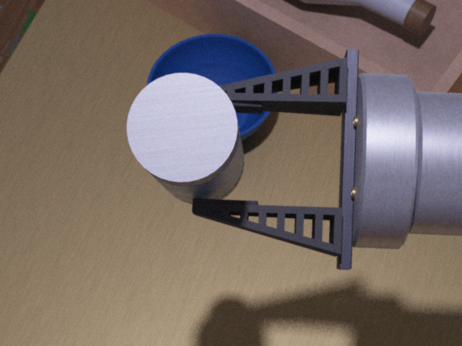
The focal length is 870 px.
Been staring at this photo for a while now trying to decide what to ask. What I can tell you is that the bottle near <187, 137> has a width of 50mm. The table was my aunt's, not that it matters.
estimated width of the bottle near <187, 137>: 50mm
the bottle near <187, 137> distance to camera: 399mm
